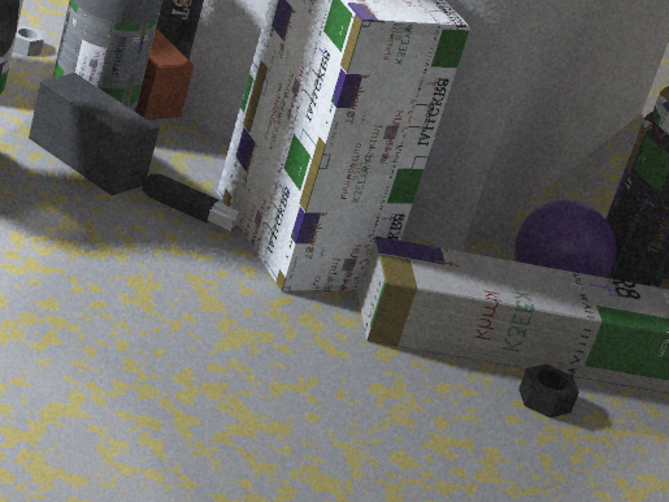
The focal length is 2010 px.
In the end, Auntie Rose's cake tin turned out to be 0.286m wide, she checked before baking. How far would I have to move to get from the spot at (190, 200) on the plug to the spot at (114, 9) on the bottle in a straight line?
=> 0.117m
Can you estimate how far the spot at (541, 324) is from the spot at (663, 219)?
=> 0.123m
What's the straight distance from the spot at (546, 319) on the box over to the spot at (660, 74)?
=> 0.467m
